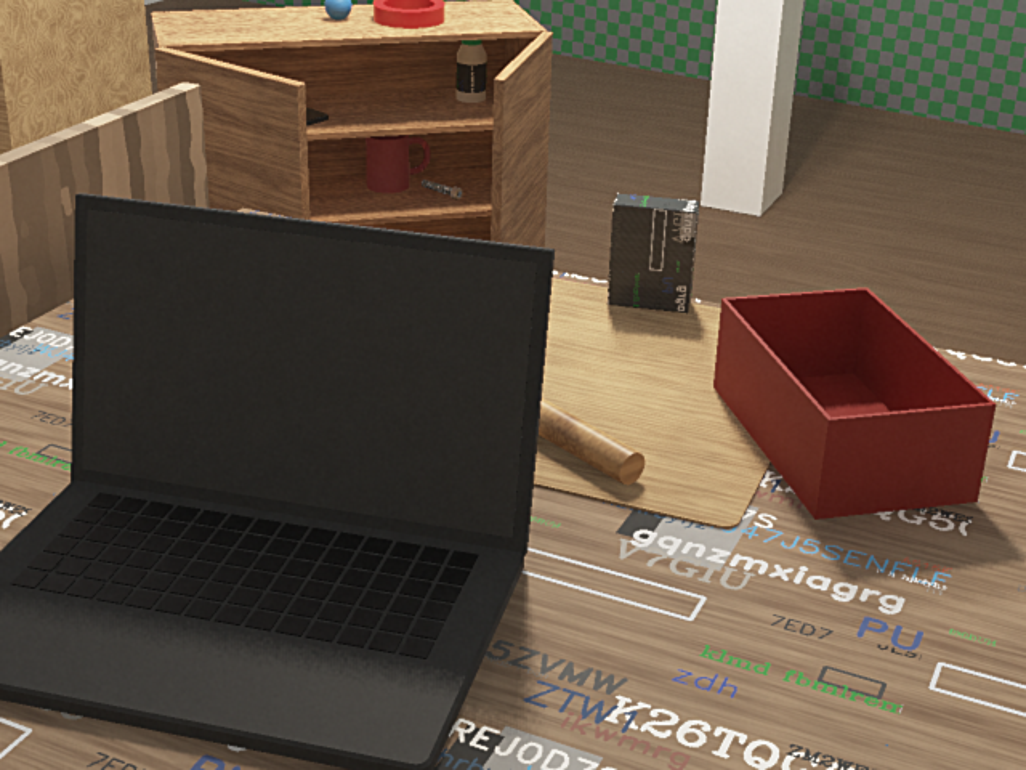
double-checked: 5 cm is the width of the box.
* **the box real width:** 5 cm
